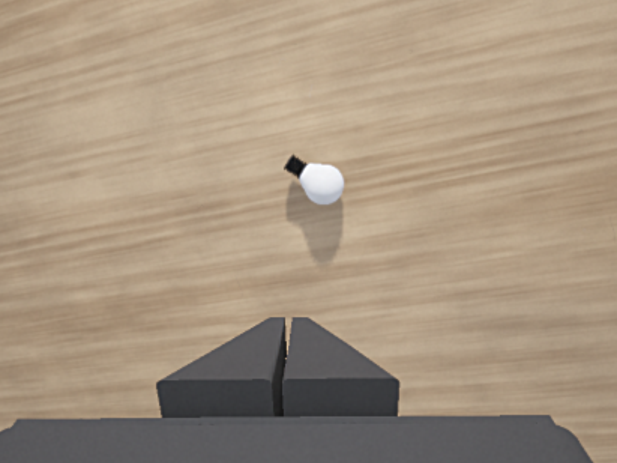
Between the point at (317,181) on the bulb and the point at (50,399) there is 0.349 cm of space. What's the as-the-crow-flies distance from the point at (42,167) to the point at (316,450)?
0.4m
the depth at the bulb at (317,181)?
0.352m
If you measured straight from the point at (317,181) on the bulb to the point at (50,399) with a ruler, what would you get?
I think there's been a mix-up: it looks like 0.349m, not 0.349 cm.
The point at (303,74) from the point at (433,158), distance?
0.111m
